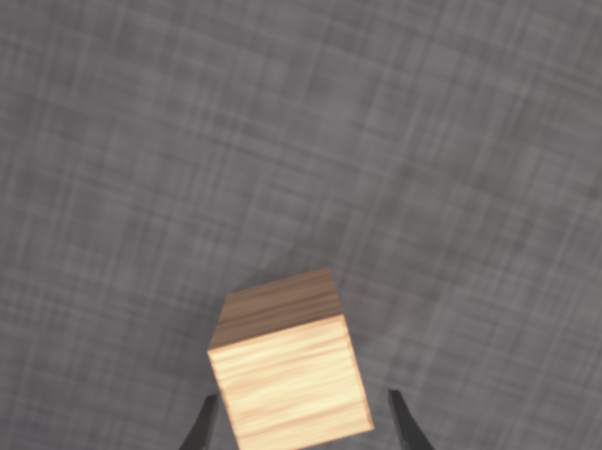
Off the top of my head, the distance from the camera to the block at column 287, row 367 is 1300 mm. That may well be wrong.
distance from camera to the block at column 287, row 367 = 166 mm
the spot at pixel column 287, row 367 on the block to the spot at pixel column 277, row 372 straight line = 3 mm
